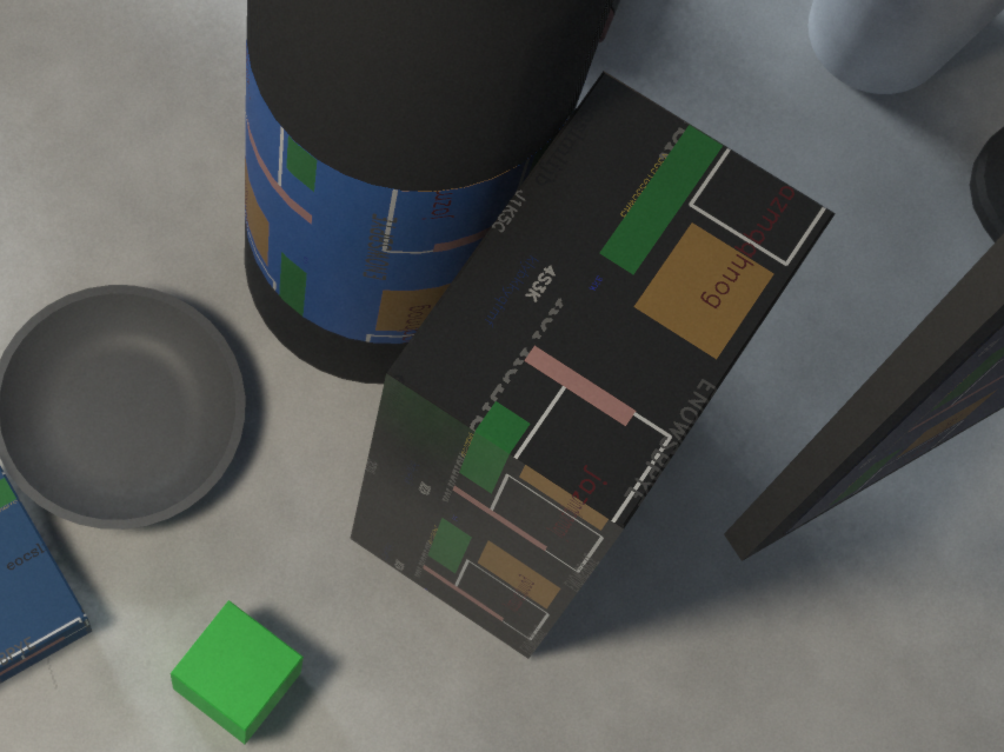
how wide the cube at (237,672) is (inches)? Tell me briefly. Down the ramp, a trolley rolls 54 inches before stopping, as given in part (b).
Measured across, the cube at (237,672) comes to 1.2 inches.

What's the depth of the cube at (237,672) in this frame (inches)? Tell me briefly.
The range from the camera to the cube at (237,672) is 24.3 inches.

